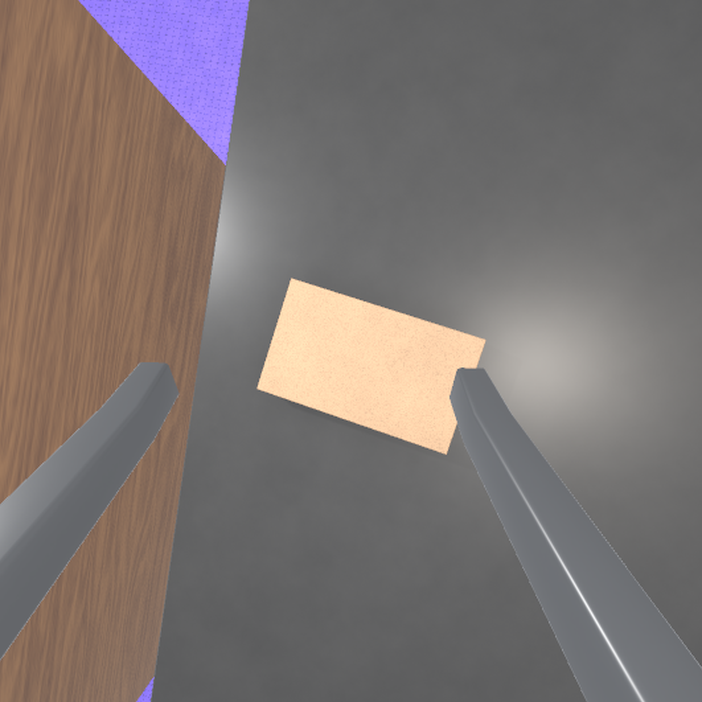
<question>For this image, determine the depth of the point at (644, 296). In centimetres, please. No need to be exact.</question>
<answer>Approximately 36 centimetres</answer>
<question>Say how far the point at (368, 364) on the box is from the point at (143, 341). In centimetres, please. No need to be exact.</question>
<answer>Approximately 64 centimetres</answer>
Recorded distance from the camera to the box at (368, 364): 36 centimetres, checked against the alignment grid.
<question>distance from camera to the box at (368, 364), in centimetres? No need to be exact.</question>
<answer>36 centimetres</answer>
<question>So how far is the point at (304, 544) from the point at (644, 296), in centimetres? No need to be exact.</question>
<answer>Approximately 45 centimetres</answer>
